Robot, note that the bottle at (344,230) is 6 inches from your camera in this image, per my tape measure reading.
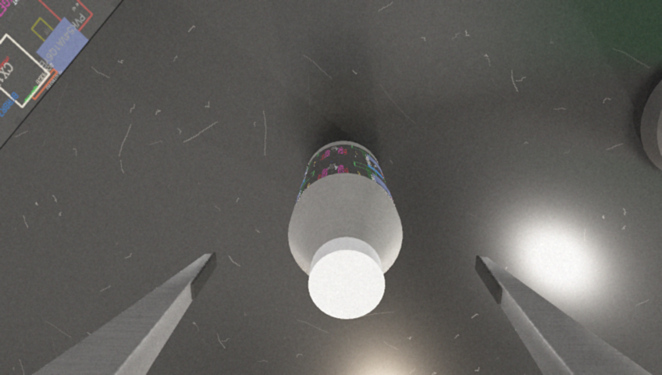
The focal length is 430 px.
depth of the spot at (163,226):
11 inches
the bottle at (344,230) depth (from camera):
6 inches
